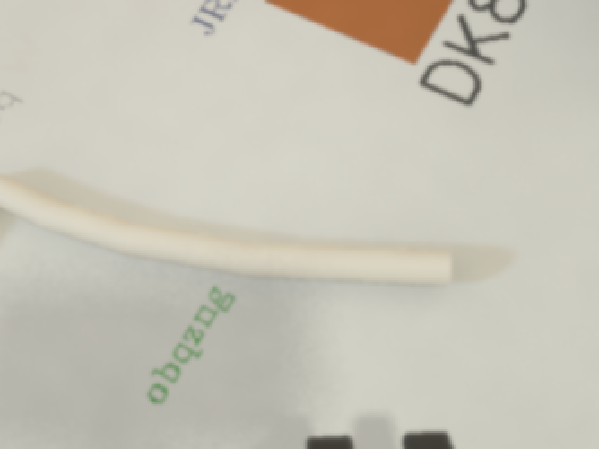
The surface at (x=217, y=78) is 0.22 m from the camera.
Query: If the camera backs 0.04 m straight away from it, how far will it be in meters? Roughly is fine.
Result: 0.26
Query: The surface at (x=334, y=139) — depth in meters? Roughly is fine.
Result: 0.21
